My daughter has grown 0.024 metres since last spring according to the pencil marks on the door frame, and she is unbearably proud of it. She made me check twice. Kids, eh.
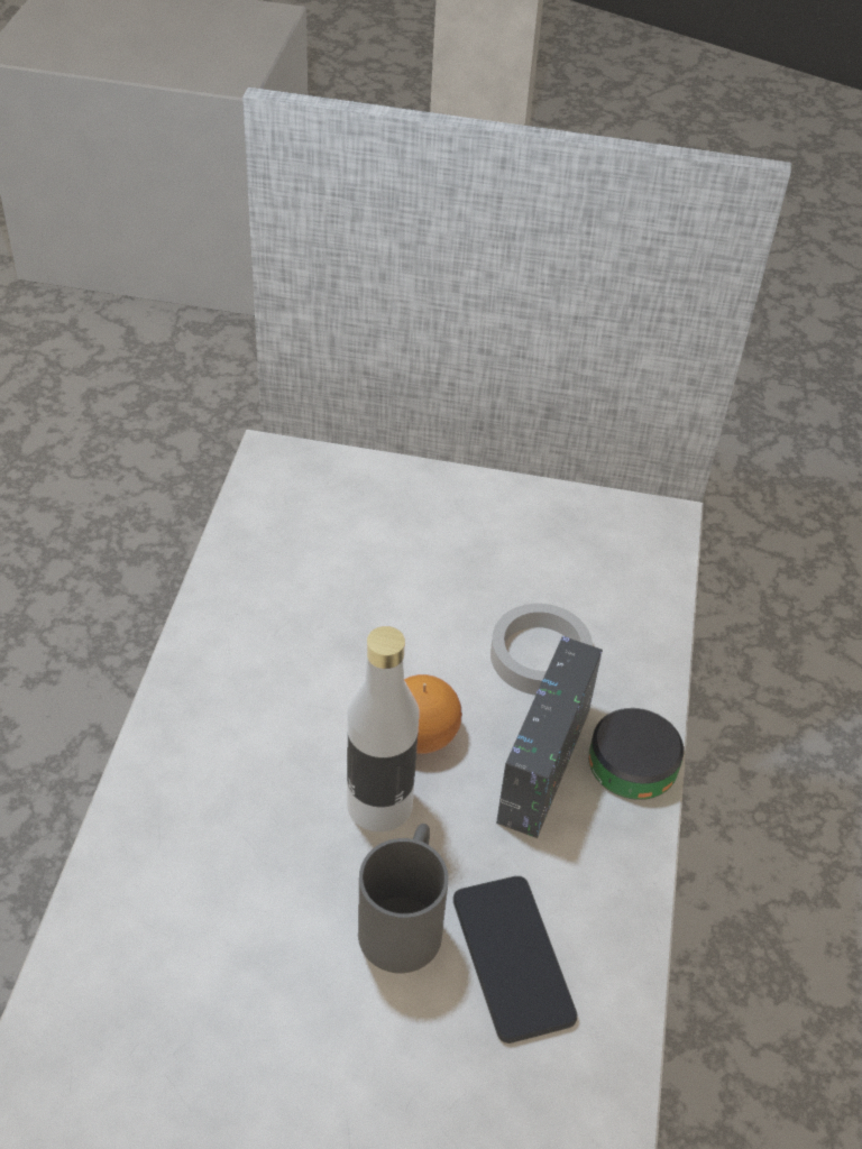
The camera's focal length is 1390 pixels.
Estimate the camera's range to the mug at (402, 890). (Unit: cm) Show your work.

Real size ≈ 6.9 cm
Endpoints: (358, 898), (446, 898)
Size in the image = 446 - 358 = 88 px
Distance = focal length × real size / size in the image = 1390 × 6.9 / 88 = 109.0 cm
